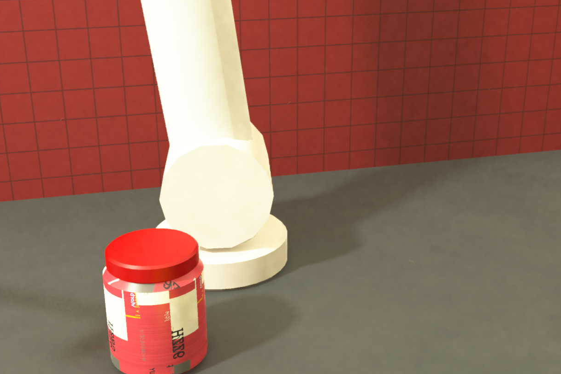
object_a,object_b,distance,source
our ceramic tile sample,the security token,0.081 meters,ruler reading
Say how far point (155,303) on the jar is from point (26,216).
0.402 meters
